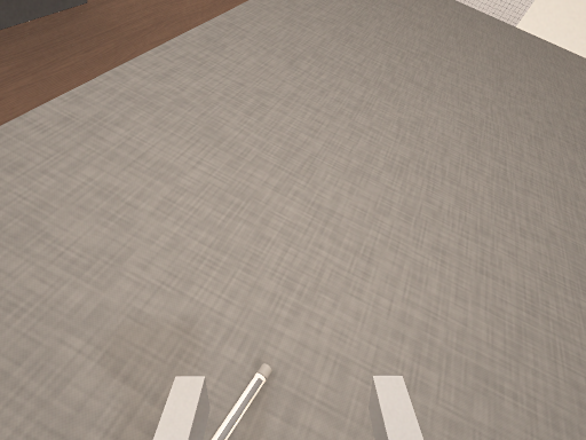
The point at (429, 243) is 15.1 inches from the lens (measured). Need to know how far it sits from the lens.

15.1 inches.

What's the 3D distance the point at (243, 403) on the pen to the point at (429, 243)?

Around 10.1 inches.

